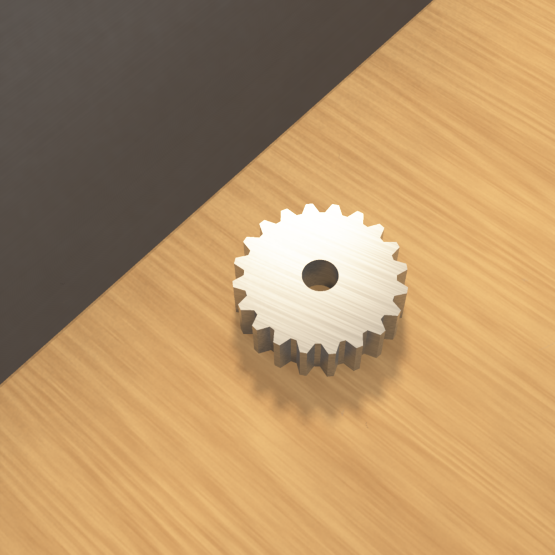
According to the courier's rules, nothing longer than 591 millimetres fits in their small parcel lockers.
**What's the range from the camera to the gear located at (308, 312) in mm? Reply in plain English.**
Measured from the camera, the gear located at (308, 312) is 279 millimetres away.

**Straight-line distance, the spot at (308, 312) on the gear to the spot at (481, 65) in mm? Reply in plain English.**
Measured point to point, the spot at (308, 312) on the gear and the spot at (481, 65) are 136 millimetres apart.

